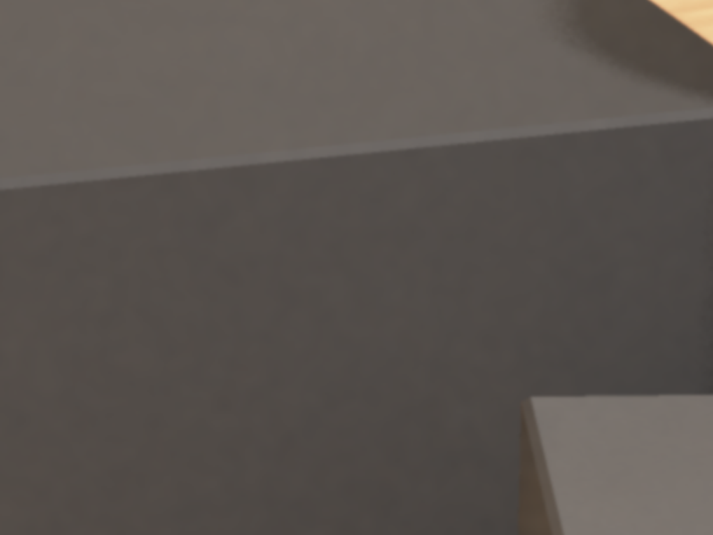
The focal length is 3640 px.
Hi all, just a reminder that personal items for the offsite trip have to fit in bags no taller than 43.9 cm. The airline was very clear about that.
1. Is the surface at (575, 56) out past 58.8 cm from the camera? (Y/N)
N
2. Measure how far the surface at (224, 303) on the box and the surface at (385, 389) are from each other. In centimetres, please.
about 1.9 cm
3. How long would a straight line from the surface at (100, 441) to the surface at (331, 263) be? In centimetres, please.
about 2.8 cm
